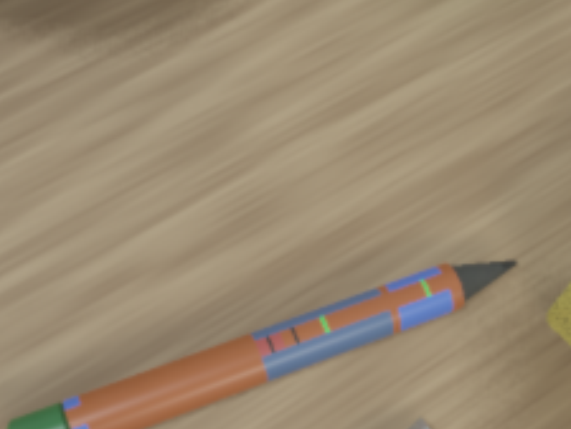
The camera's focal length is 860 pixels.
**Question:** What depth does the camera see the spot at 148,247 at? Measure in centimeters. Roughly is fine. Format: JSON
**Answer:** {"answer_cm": 21}

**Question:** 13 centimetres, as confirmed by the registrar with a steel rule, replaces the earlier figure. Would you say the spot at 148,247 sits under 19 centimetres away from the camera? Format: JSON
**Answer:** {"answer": true}

